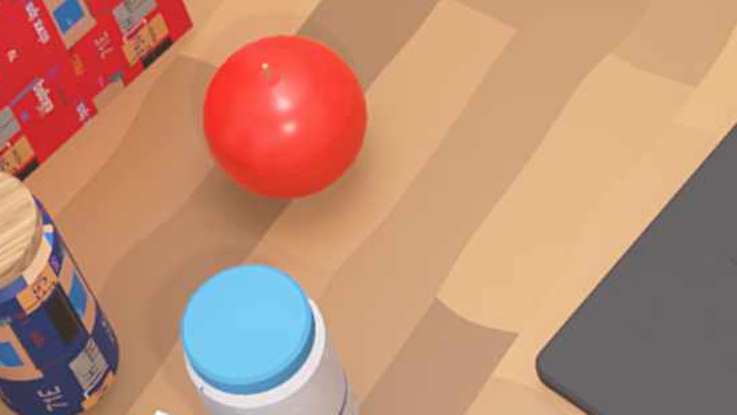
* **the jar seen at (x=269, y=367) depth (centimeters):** 122
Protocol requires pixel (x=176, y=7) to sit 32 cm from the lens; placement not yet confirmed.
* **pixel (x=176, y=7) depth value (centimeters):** 143
